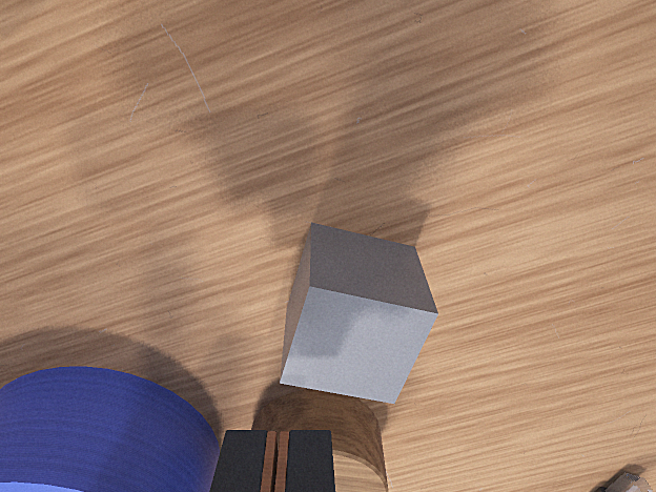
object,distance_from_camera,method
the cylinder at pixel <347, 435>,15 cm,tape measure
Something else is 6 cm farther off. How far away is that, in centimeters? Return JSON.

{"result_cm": 21}

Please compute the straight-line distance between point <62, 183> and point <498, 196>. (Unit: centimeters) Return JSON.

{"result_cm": 11.6}

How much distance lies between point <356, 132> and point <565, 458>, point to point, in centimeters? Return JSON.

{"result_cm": 15.6}

